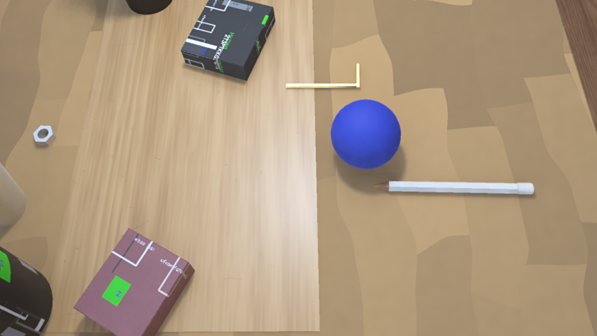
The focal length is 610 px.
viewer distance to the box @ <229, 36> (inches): 26.5
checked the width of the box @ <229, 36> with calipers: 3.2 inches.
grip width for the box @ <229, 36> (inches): 3.2
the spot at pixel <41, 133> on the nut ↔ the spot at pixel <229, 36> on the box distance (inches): 9.1
